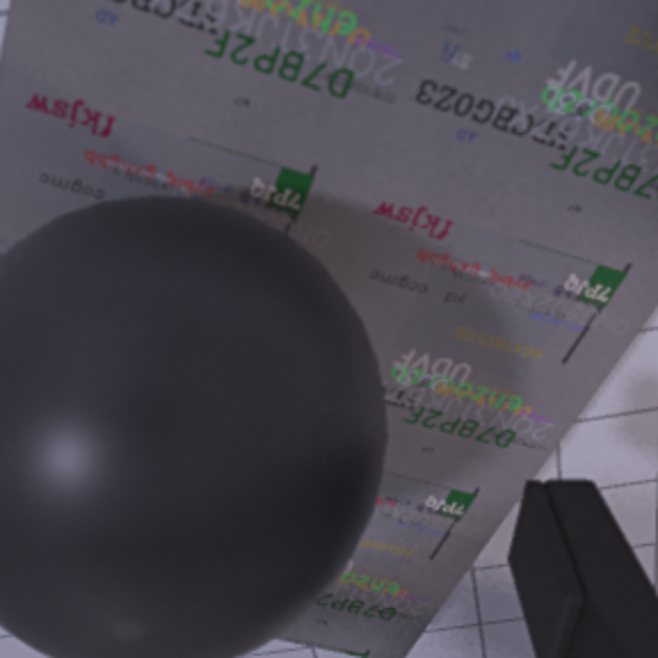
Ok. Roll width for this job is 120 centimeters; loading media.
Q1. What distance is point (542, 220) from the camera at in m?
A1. 0.138 m

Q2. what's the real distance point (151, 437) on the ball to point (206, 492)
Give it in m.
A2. 0.008 m

